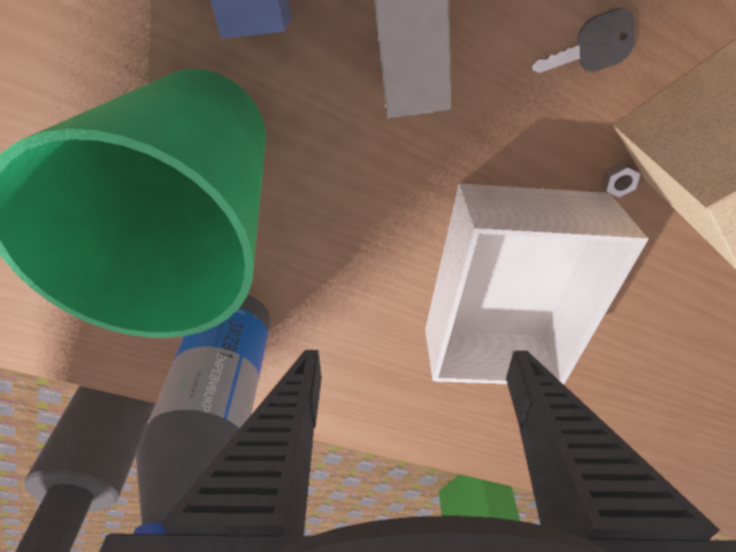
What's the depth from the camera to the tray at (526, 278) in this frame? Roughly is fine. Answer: 30 cm
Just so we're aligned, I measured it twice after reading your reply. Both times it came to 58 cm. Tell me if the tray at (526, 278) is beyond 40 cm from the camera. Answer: Yes
